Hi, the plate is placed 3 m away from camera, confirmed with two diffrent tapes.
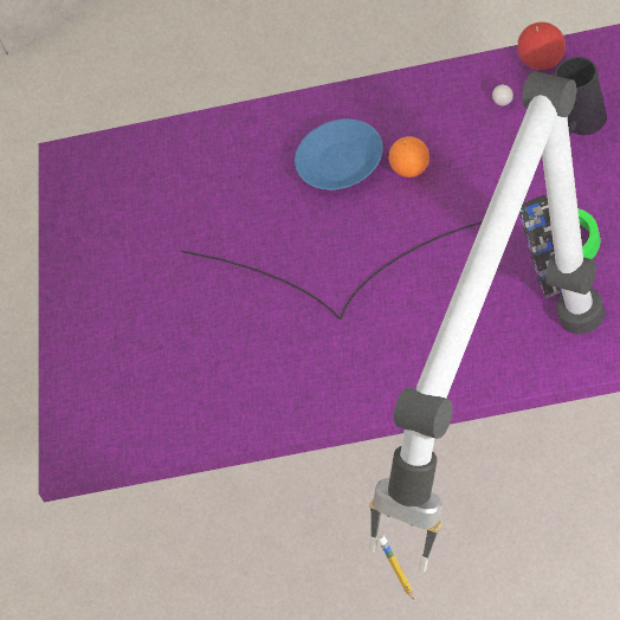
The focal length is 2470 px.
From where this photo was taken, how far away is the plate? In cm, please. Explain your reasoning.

Depth = 300.0 cm (as stated)
No estimate is needed, so the answer is 300.0 cm.
